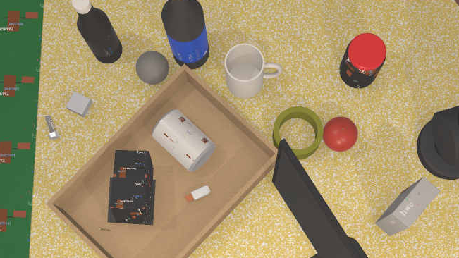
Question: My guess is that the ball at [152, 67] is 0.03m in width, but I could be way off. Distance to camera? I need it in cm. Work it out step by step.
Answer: Real span ≈ 6.5 cm
Endpoints: (135, 67), (168, 67)
Span in pixels = 168 - 135 = 33 px
Focal length ≈ 680 px
Distance from the camera = focal length × real span / span in pixels = 680 × 6.5 / 33 = 133.9 cm
